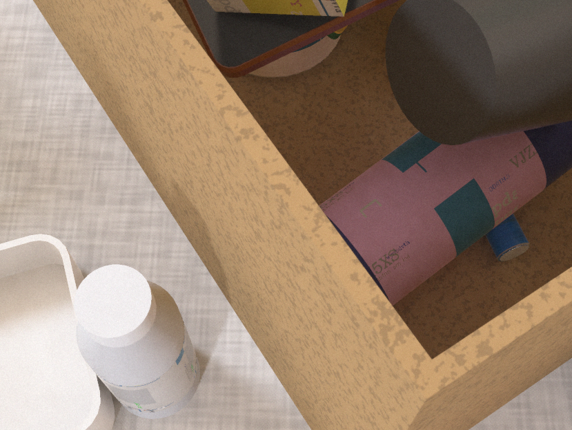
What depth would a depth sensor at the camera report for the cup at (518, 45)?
about 299 millimeters
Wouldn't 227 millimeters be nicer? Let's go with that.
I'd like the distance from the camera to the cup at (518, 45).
about 299 millimeters
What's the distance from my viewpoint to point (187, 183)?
about 355 millimeters
